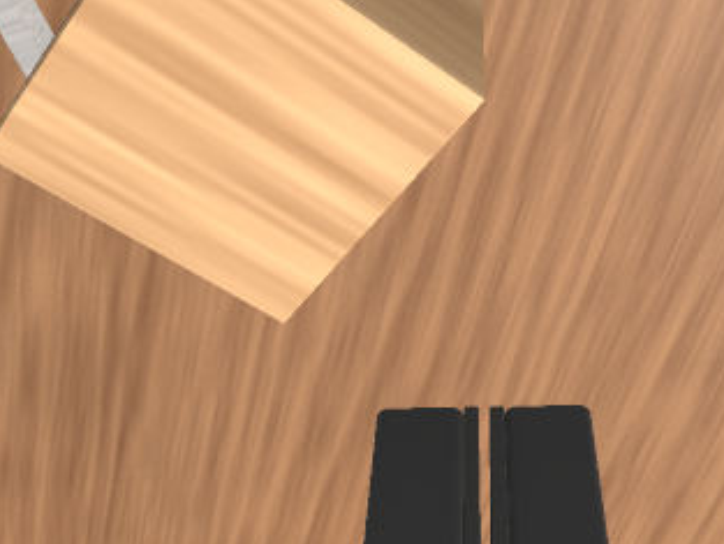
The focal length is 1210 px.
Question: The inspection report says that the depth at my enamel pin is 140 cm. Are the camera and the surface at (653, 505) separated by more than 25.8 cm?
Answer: No

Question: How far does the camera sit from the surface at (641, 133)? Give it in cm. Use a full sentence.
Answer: Seen from the camera, the surface at (641, 133) lies at a depth of 16.5 cm.

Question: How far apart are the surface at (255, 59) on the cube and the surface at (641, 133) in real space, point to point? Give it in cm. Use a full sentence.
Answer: The 3D distance between the surface at (255, 59) on the cube and the surface at (641, 133) comes to 6.6 cm.

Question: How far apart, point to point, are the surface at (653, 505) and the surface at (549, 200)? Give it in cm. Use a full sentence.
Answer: From the surface at (653, 505) to the surface at (549, 200) it is 6.8 cm.

